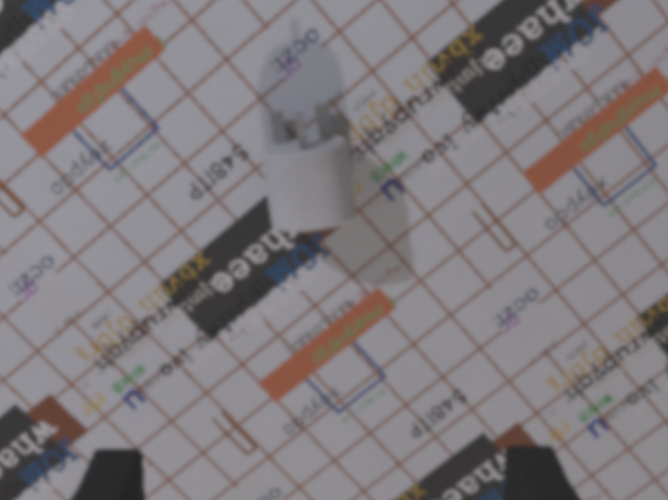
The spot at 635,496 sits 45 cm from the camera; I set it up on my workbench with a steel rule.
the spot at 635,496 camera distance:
45 cm
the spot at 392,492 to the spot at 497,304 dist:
10.1 cm
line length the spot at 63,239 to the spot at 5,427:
9.2 cm
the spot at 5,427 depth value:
42.5 cm
